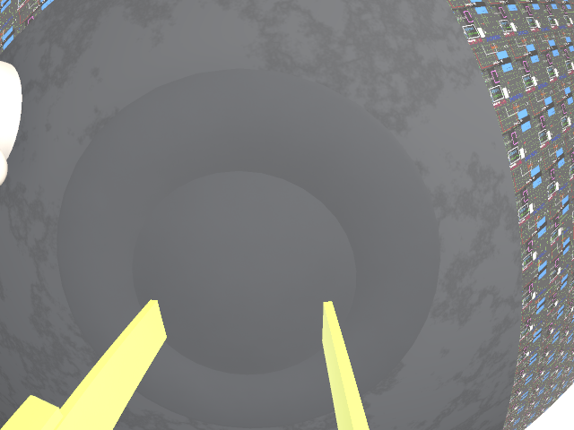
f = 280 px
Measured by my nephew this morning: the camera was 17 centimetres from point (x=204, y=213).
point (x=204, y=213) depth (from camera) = 17 centimetres
